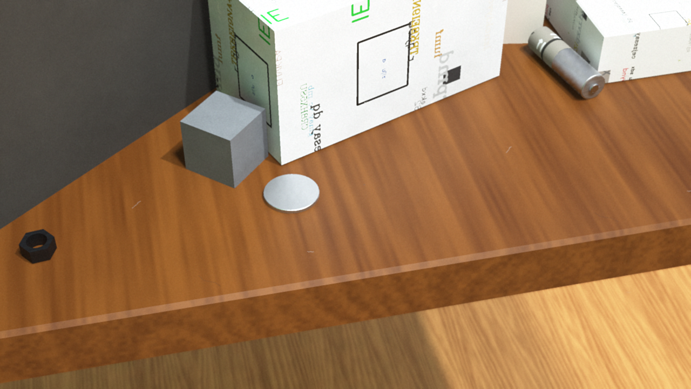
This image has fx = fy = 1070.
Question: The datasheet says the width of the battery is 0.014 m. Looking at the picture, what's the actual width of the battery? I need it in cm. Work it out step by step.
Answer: Real span = 1.4 cm (as stated)
So the width is 1.4 cm.
